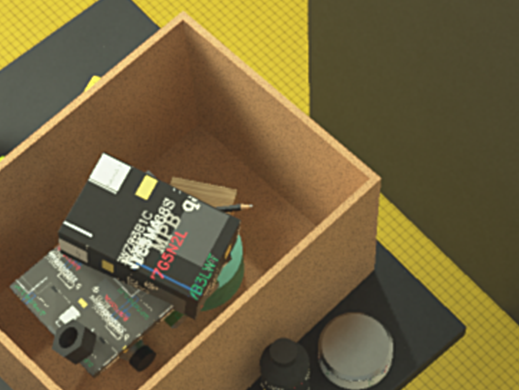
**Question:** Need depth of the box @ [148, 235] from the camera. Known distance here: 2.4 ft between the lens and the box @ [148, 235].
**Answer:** 2.4 ft

